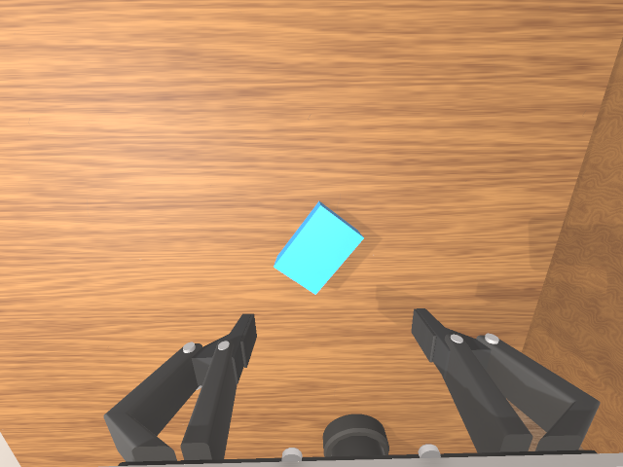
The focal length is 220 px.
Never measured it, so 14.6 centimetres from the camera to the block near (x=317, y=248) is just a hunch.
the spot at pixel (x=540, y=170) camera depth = 21.1 centimetres.
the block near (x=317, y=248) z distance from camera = 20.2 centimetres.
